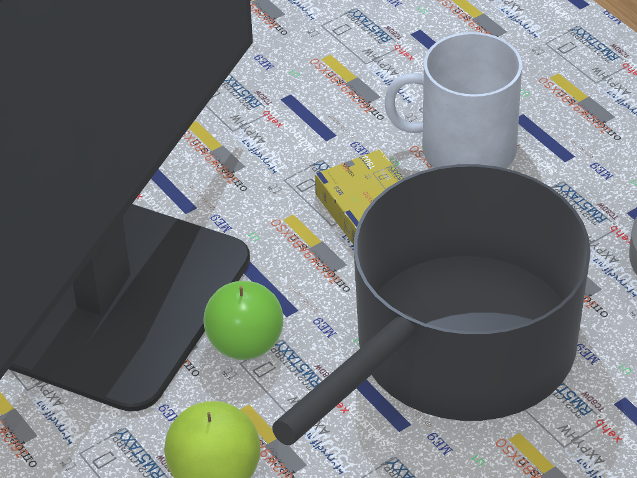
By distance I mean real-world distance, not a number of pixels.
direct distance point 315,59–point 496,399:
0.5 meters.
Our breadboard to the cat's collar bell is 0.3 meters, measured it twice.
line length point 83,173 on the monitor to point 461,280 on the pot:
0.4 meters.
